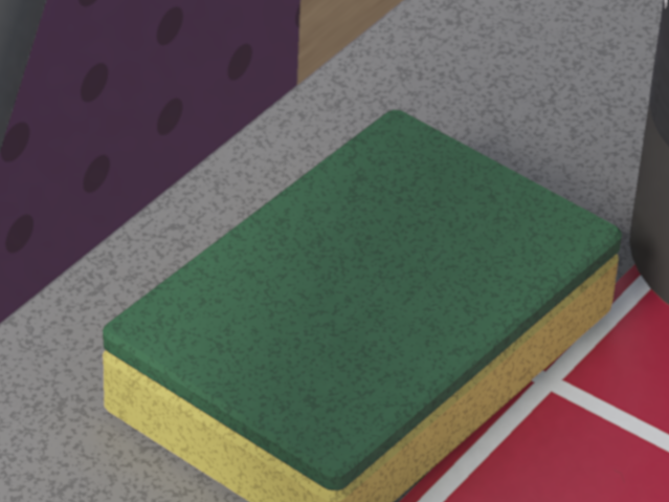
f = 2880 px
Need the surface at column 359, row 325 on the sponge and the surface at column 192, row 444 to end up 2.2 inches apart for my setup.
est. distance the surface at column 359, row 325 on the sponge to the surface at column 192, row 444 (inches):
1.7
